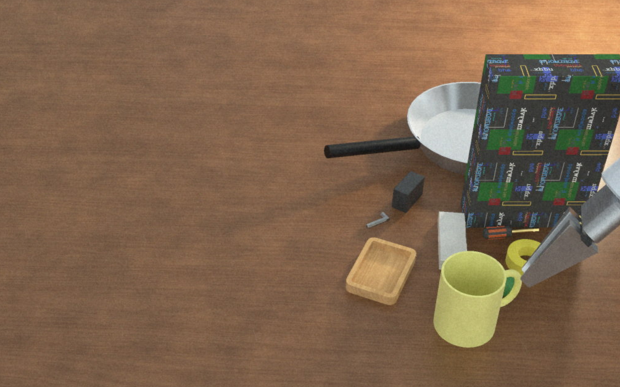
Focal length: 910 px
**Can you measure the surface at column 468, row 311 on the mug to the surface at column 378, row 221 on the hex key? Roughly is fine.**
About 27 cm.

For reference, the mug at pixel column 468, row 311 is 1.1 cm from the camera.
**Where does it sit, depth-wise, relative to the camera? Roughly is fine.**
About 121 cm, going by the photo. Is 1.1 cm a typo?

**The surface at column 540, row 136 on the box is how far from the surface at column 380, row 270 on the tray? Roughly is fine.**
About 30 cm.

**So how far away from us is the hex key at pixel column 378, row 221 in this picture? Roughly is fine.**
About 143 cm.

